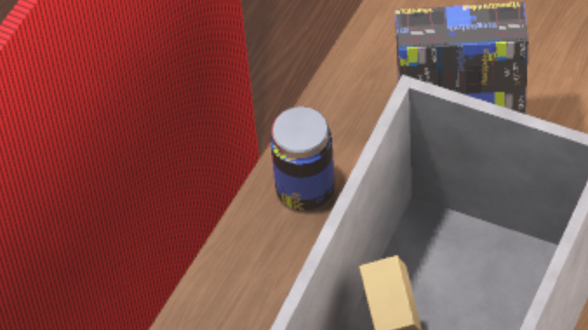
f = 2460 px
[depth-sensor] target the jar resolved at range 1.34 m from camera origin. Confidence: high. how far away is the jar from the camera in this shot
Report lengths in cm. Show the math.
Distance = 134.0 cm (as stated)
There's nothing to calculate: the depth is 134.0 cm.
